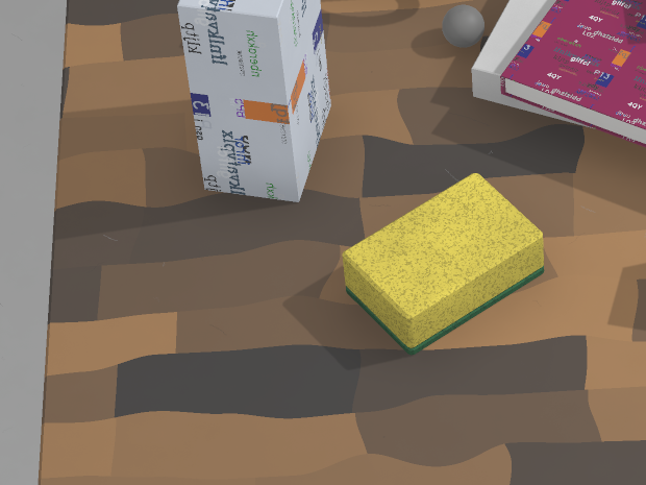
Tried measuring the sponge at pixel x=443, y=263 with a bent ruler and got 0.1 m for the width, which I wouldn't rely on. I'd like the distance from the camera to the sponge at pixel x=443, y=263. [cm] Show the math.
True size: about 7.8 cm
Edges: (411, 210), (476, 314)
Size in the image = sqrt((476 - 411)^2 + (314 - 210)^2) = 123 px
Focal length: about 3150 px
Depth = focal length * true size / size in the image = 3150 * 7.8 / 123 = 199.8 cm
